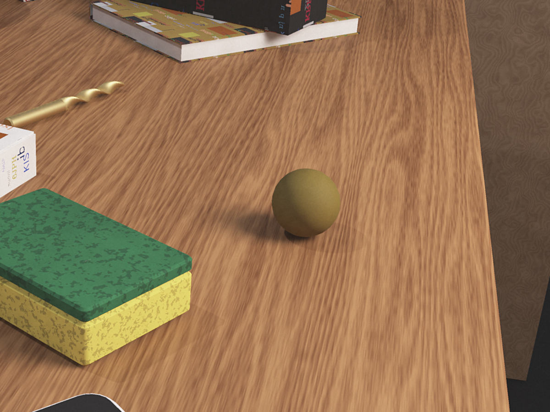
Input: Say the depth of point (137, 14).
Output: 756 mm
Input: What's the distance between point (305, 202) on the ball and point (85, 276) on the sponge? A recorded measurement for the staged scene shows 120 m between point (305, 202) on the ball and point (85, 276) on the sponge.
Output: That 120 m doesn't fit this picture. I'd estimate 121 mm.
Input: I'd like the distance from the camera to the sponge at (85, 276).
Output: 379 mm
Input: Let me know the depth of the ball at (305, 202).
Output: 461 mm
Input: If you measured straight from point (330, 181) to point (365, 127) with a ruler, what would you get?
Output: 156 mm
